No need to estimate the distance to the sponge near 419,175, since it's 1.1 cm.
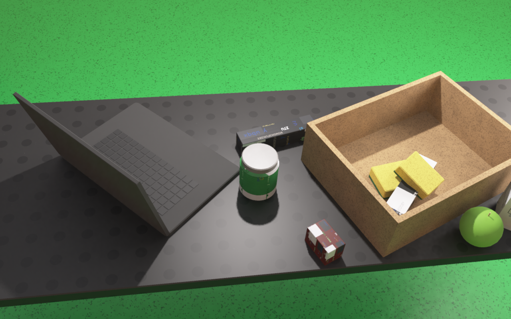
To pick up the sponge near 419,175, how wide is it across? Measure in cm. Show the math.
1.1 cm can't be right, so I'll go by the picture.
Depth ≈ 106.9 cm
Edge pixels: (404, 160), (433, 190)
Size in the image = √((433 - 404)² + (190 - 160)²) = 42 px
Focal length ≈ 500 px
Physical size = depth × size in the image / focal length = 106.9 × 42 / 500 = 9.0 cm
